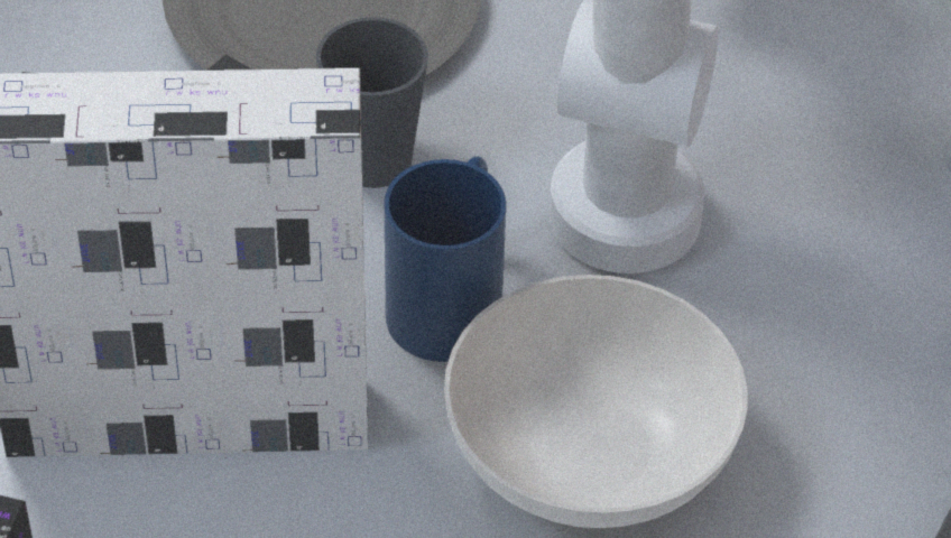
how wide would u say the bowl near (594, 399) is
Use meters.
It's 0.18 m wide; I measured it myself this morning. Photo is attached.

0.18

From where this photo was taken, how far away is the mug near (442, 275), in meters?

1.56

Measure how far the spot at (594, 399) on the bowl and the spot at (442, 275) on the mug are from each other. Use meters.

0.13

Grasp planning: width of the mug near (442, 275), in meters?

0.07

